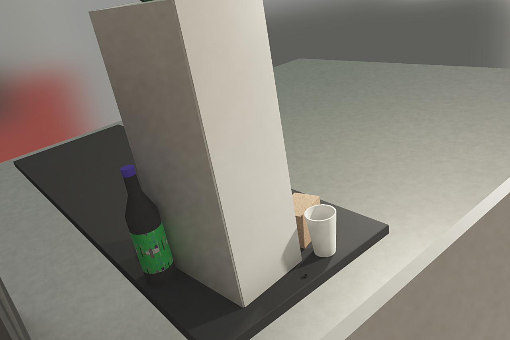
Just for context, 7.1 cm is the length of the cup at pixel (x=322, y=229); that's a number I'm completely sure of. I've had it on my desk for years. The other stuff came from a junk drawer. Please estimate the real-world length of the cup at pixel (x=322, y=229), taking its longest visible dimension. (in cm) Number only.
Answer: 7.1
